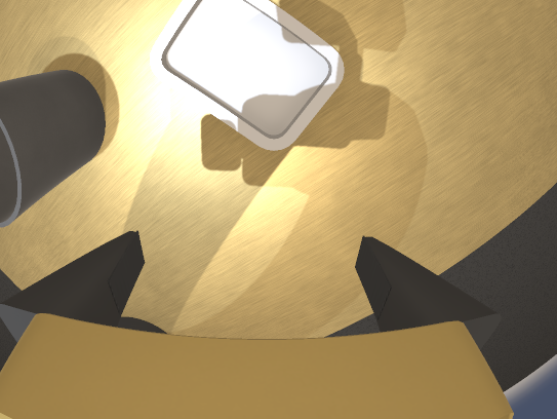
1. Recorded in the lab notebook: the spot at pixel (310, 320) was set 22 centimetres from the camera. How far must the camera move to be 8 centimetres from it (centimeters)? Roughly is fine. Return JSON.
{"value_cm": 14}
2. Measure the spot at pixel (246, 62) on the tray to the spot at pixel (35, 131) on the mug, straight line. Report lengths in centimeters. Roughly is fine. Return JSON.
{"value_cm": 10}
